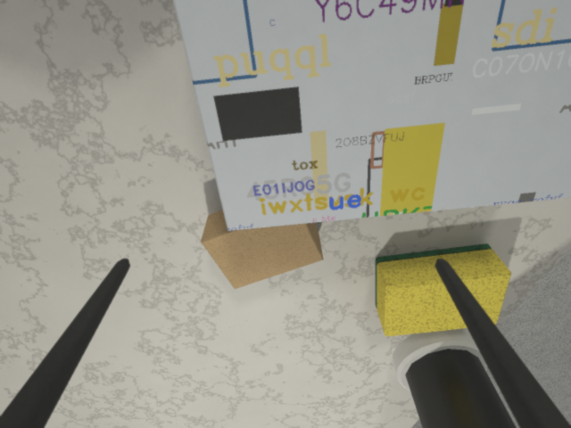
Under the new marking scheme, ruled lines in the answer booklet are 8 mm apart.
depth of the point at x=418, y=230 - 278 mm.
